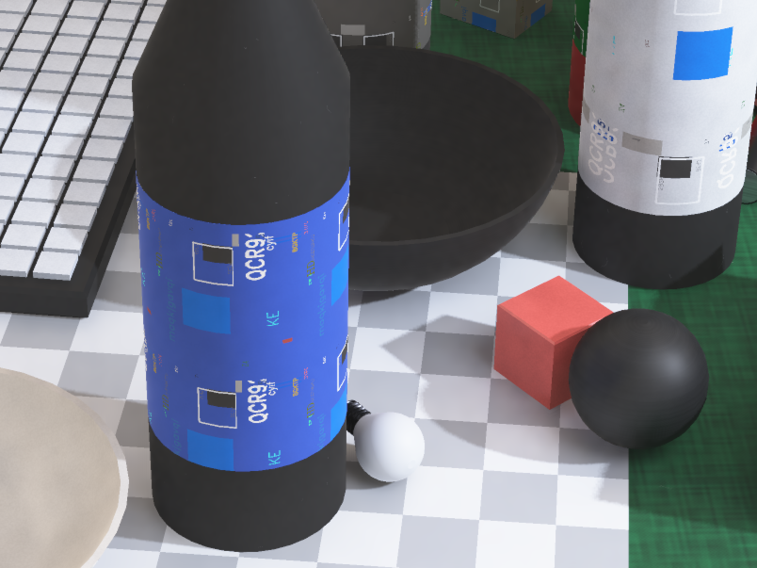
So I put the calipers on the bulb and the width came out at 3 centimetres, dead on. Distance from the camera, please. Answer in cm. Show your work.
Real span = 3.0 cm (given)
Edge pixels: (354, 436), (423, 456)
Apparent span = √((423 - 354)² + (456 - 436)²) = 72 px
Focal length ≈ 2230 px
Distance = focal length × real span / apparent span = 2230 × 3.0 / 72 = 92.9 cm
